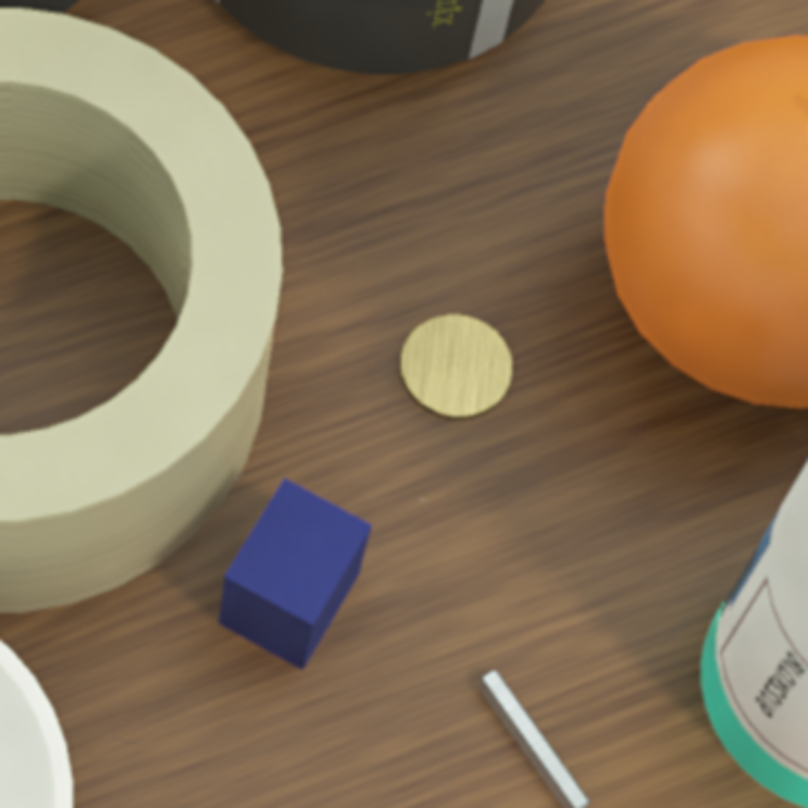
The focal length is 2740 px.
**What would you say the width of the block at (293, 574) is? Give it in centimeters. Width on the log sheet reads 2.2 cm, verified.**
2.2

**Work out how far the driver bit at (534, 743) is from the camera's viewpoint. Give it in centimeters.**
52.6

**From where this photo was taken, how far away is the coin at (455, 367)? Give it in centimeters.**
56.4

